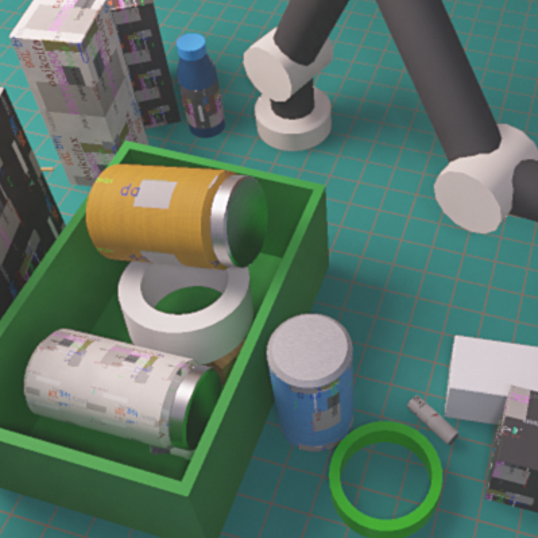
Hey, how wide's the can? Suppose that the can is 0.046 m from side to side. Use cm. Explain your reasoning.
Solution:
Physical span ≈ 4.6 cm (from the question)
So the width is 4.6 cm.
